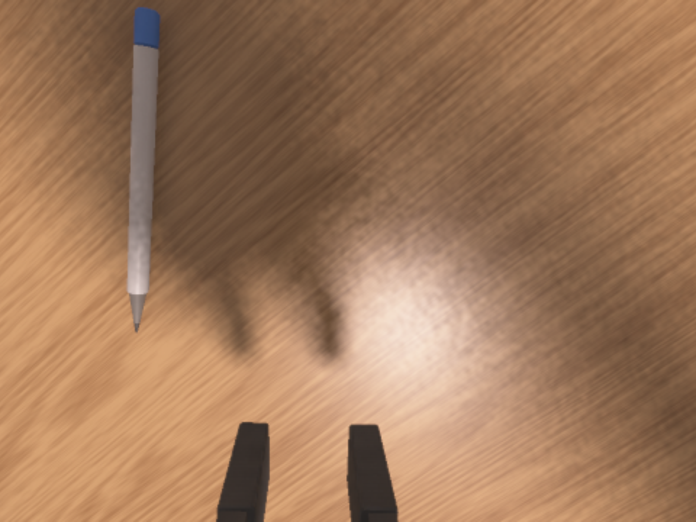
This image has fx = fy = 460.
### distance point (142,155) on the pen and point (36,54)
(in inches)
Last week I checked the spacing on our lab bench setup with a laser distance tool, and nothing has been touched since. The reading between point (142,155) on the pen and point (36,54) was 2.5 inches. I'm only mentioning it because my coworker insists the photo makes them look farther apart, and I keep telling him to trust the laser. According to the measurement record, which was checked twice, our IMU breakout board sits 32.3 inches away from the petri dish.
I'll go with the given 2.5 inches.

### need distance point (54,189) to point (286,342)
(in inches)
5.2 inches

